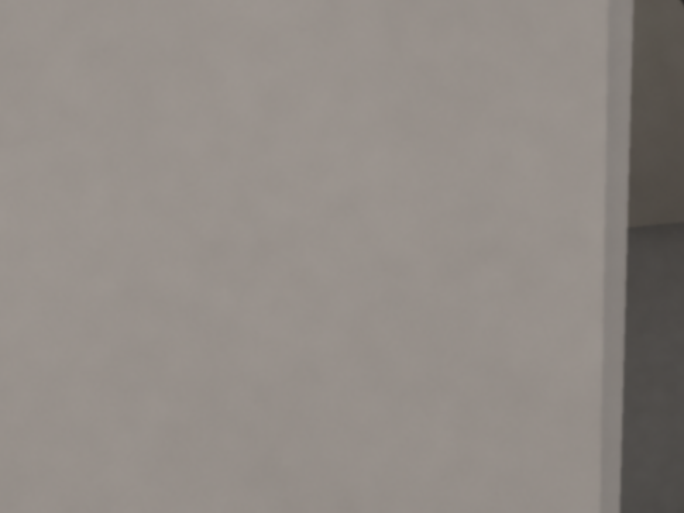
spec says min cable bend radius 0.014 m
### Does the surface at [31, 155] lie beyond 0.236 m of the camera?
nope

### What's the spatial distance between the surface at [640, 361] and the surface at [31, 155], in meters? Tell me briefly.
Just about 0.839 m.

